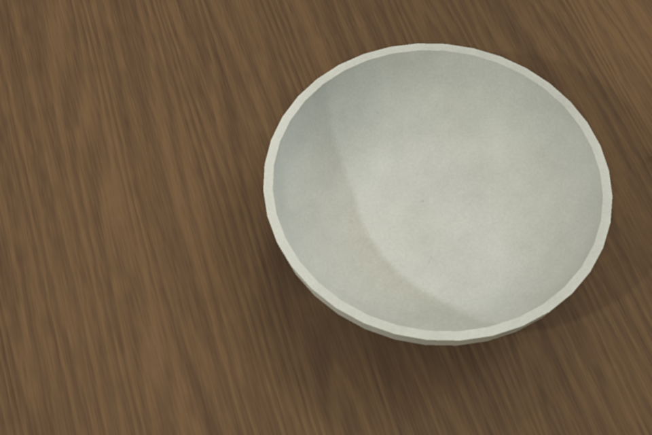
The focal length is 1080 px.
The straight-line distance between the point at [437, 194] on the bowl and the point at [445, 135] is 2.3 cm.
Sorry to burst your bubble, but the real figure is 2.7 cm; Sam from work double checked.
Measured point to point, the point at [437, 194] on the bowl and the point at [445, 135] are 2.7 cm apart.
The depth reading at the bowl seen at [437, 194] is 45 cm.
